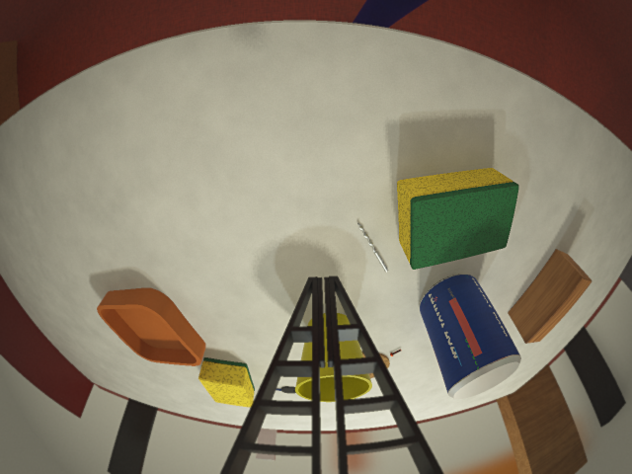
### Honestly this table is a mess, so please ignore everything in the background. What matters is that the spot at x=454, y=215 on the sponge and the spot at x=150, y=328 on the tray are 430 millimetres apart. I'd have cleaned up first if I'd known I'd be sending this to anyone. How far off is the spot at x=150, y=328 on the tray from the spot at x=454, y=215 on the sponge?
430 millimetres

